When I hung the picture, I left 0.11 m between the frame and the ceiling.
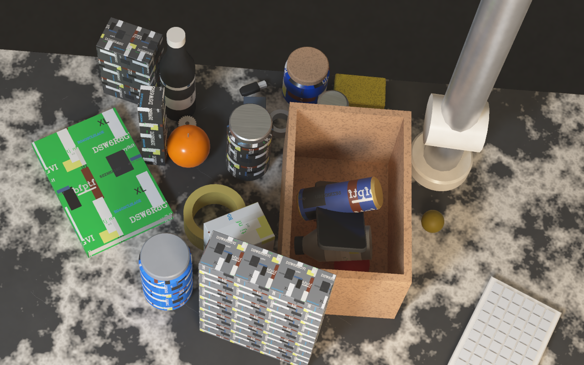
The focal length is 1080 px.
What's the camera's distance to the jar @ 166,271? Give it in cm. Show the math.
Real size ≈ 8.0 cm
Edges: (140, 272), (192, 270)
Size in the image = √((192 − 140)² + (272 − 270)²) = 52 px
Distance from the camera = focal length × real size ÷ size in the image = 1080 × 8.0 ÷ 52 = 166.2 cm
